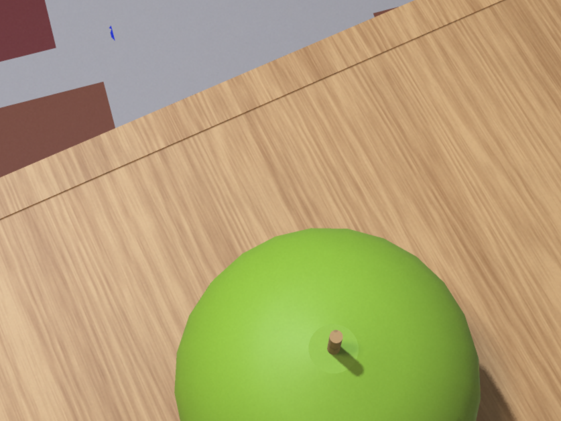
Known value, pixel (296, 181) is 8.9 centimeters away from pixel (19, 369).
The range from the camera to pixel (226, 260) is 25.7 centimeters.
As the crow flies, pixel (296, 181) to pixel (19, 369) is 8.9 centimeters.
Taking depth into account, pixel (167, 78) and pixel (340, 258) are 62.8 centimeters apart.
